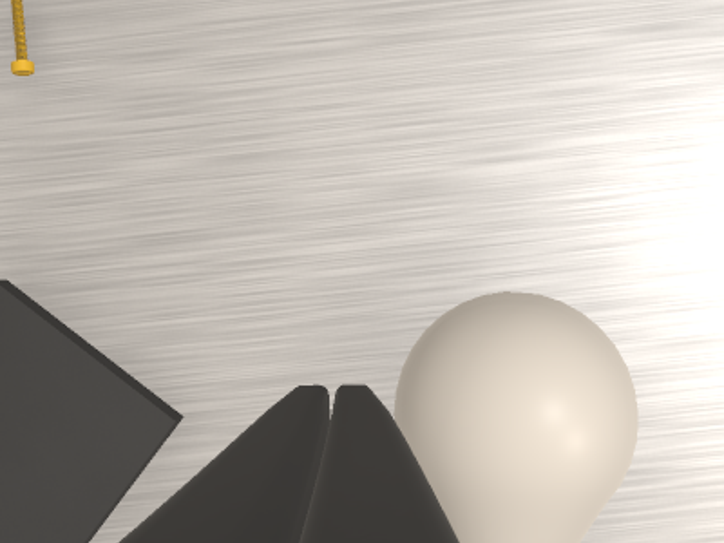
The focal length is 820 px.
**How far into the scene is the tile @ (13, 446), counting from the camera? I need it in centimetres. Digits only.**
21.6

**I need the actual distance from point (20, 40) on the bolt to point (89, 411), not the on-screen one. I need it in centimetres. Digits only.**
10

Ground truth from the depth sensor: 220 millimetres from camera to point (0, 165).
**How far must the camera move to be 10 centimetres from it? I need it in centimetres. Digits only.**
12

